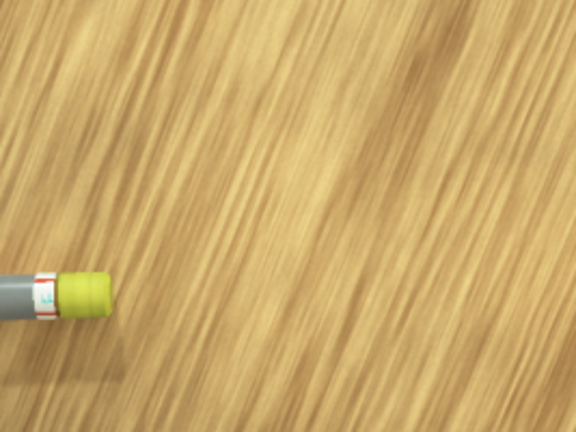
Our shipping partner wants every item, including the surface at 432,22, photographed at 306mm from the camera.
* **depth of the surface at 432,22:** 189mm
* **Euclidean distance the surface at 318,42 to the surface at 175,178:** 44mm
